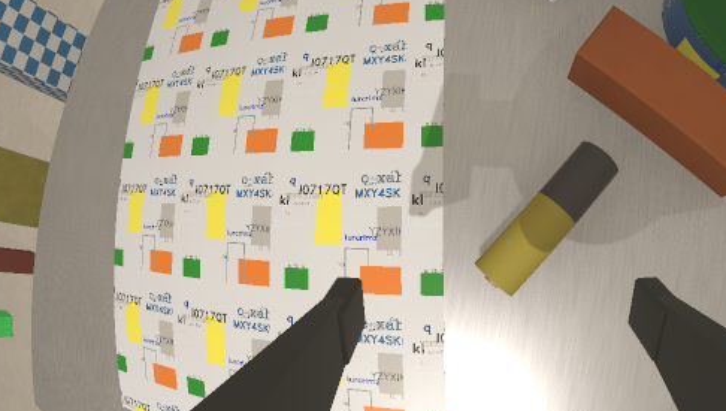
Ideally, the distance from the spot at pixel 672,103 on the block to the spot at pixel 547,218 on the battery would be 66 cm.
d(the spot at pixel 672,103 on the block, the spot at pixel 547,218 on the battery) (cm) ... 7.2
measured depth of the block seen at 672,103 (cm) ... 13.4
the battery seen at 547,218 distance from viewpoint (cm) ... 15.4
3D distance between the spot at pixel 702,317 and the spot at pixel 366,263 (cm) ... 14.4
